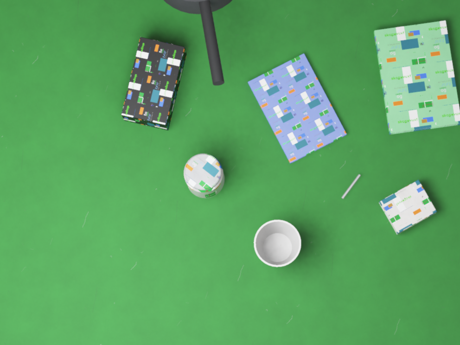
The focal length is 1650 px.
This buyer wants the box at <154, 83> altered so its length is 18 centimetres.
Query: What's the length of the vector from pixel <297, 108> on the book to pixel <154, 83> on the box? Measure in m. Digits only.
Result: 0.28
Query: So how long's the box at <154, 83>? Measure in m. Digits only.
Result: 0.16
